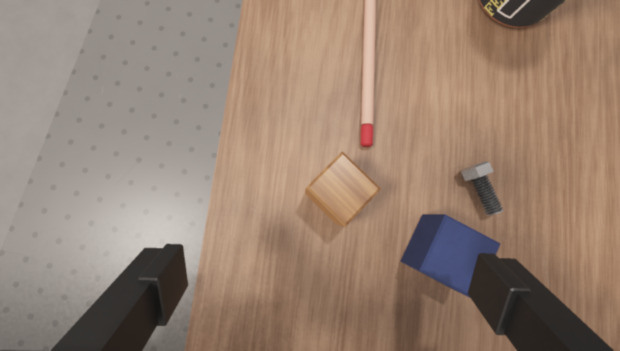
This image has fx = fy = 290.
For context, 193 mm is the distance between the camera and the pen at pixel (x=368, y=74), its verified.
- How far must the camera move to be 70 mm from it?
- 123 mm
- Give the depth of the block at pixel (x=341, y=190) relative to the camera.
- about 149 mm
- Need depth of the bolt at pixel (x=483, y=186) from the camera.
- about 182 mm
